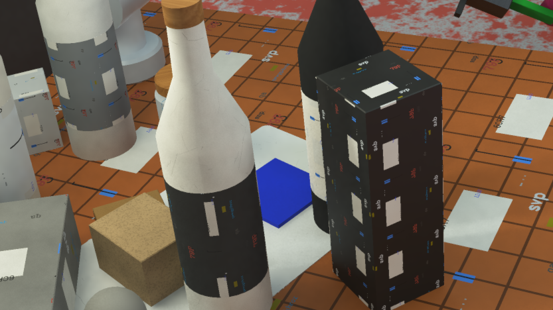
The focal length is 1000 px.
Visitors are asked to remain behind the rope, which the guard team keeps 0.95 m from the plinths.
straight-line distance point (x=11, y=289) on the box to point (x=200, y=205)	0.189 m.
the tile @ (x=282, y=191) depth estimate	1.03 m.
